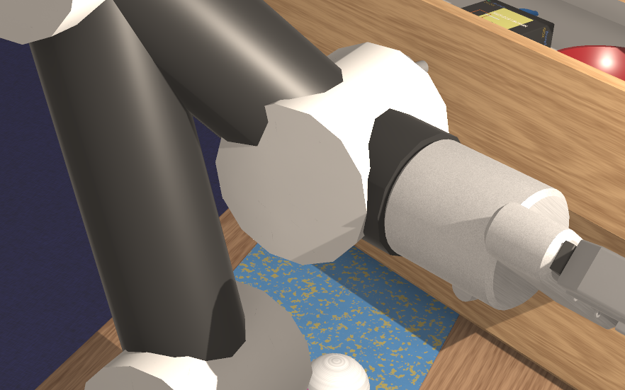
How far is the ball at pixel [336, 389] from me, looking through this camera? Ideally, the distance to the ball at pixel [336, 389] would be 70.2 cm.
Roughly 97.1 cm.
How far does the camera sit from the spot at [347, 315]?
Roughly 113.6 cm.
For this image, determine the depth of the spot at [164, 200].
Roughly 70 cm.
